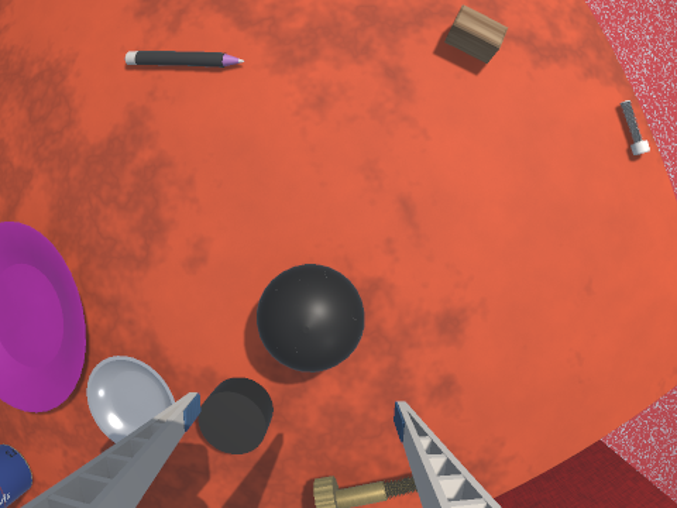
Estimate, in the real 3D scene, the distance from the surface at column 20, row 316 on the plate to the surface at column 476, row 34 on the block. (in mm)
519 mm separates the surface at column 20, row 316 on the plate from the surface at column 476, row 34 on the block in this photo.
519

